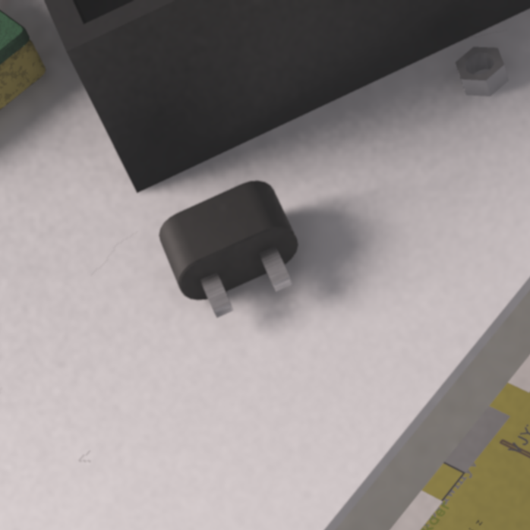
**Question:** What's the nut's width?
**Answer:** 1.6 cm.

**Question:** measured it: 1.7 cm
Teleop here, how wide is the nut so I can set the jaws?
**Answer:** 1.7 cm.

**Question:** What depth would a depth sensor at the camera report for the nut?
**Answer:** 81.7 cm.

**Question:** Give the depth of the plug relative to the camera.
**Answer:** 77.3 cm.

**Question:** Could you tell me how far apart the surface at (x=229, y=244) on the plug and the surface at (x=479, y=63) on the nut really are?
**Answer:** 12.7 cm.

